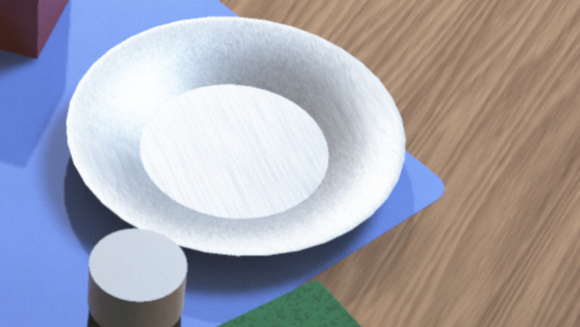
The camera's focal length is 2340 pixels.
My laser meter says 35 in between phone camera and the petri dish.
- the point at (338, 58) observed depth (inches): 44
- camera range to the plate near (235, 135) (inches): 43
